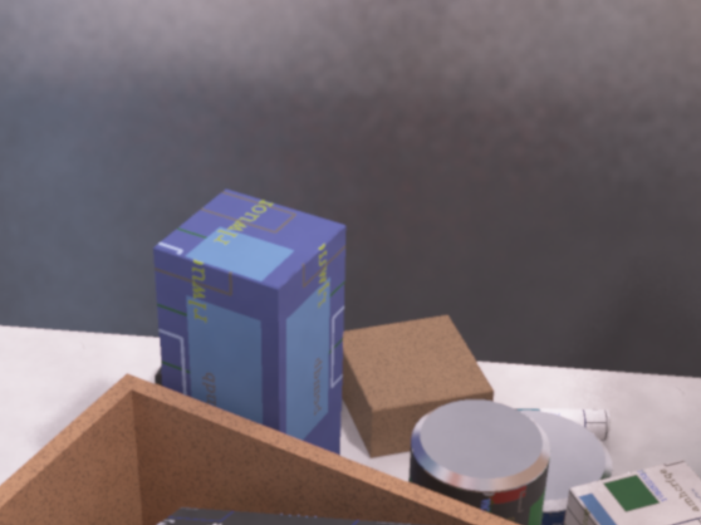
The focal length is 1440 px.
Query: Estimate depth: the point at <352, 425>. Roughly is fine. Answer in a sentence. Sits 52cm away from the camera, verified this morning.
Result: That's given as 52cm.
